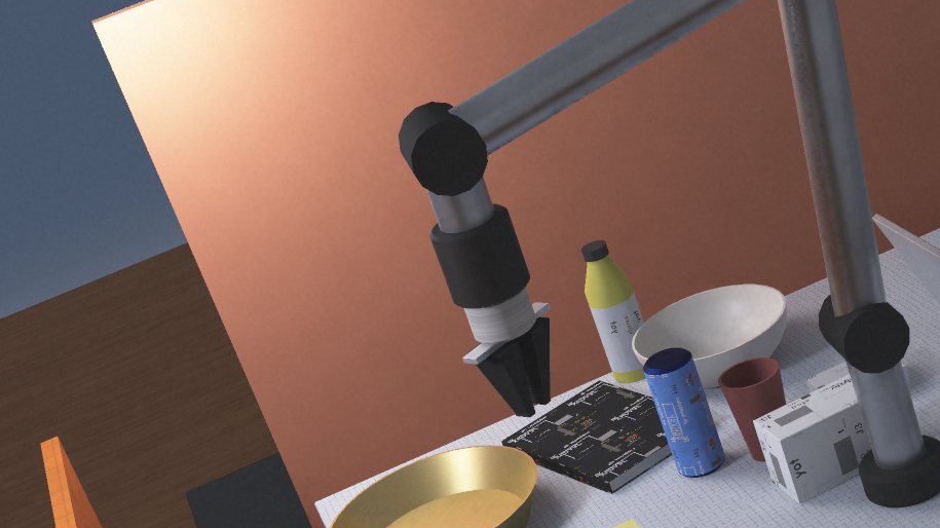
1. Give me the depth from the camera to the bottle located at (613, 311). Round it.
243 centimeters
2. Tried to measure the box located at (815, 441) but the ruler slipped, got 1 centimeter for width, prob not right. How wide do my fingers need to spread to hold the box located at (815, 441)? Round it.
11 centimeters
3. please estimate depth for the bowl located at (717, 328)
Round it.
248 centimeters
